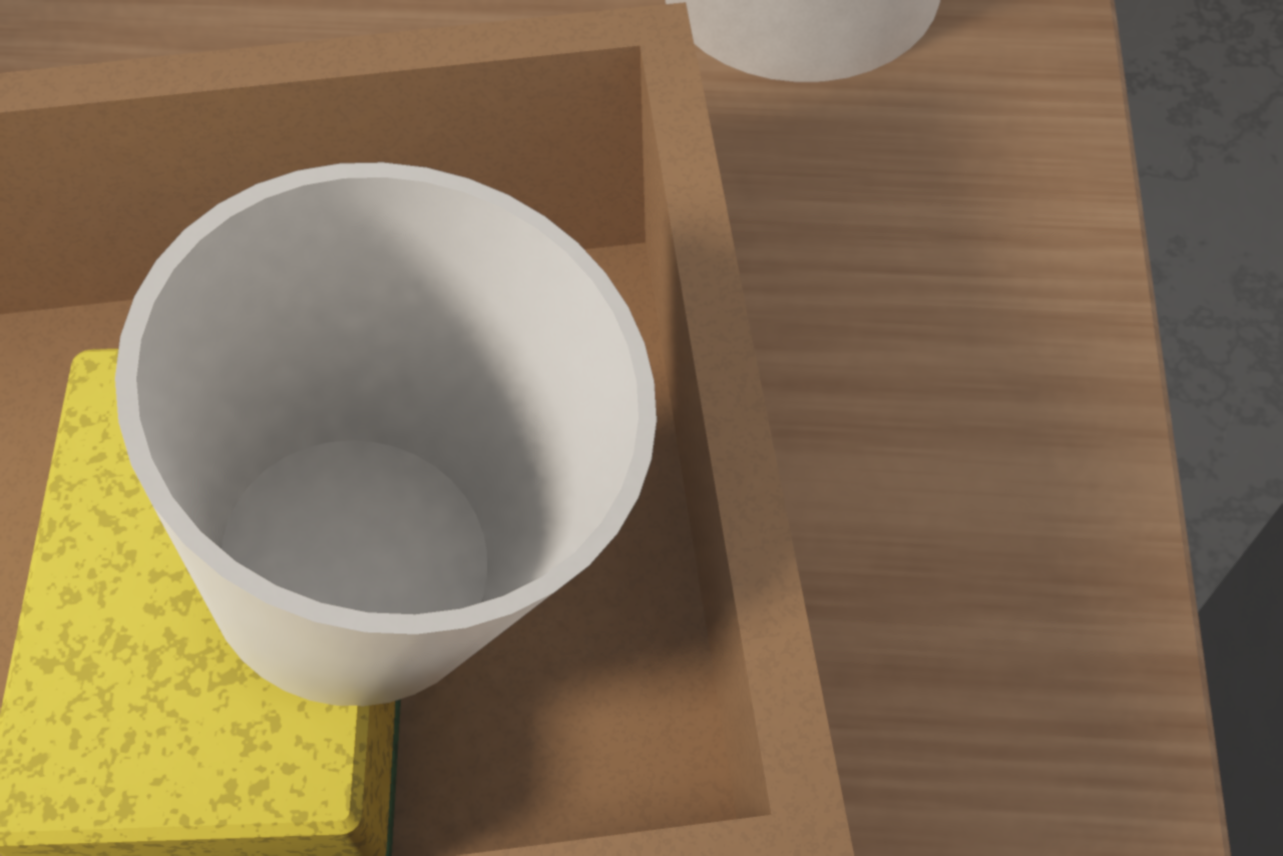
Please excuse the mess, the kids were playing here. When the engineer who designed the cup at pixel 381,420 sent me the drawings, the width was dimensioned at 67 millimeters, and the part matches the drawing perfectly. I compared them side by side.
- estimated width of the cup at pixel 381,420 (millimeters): 67
